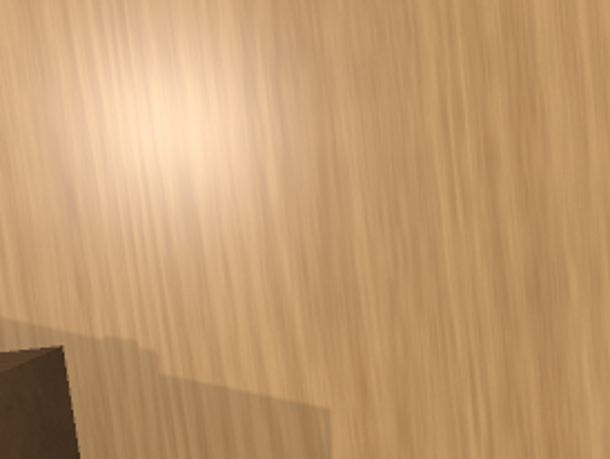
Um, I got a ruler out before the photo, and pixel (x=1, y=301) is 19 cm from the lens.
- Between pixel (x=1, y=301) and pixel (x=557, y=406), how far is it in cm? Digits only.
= 14.2
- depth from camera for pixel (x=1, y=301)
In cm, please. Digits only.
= 19
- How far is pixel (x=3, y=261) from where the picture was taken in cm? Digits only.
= 18.9
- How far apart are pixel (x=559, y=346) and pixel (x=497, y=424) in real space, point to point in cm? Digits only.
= 2.5
